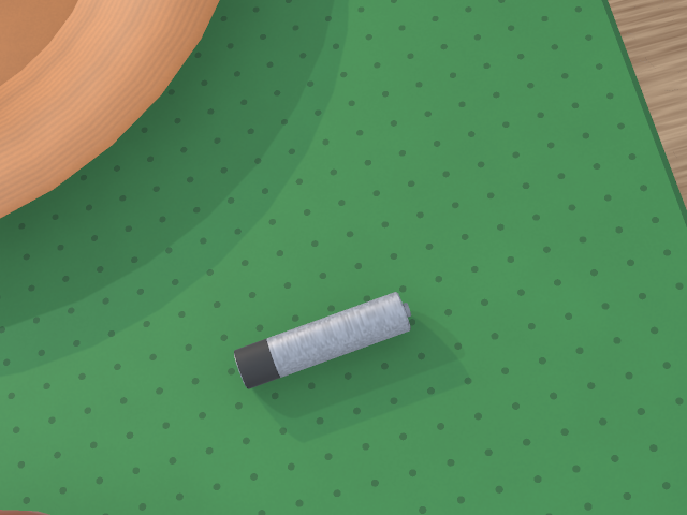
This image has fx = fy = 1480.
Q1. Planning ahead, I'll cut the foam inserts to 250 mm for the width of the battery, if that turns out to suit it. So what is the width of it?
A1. Around 10 mm across.

